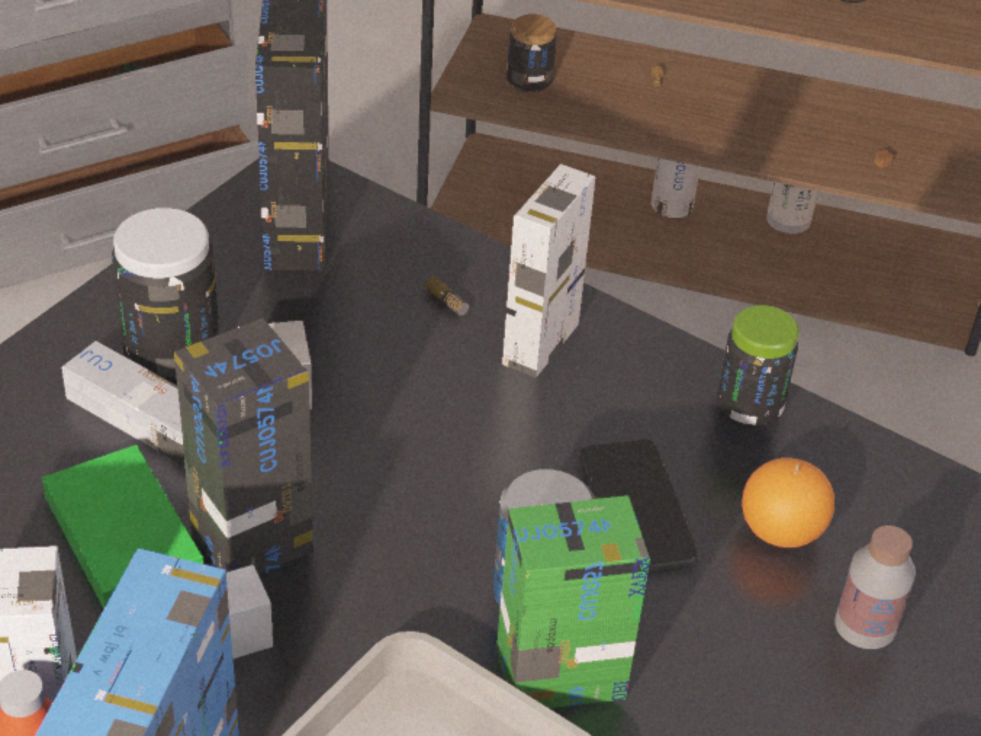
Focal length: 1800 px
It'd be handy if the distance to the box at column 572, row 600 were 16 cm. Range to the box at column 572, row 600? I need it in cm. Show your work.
Actual size ~ 10.2 cm
Endpoints: (502, 594), (640, 606)
Size in pixels = sqrt((640 - 502)**2 + (606 - 594)**2) = 139 px
Distance from the camera = focal length * actual size / size in pixels = 1800 * 10.2 / 139 = 132.1 cm
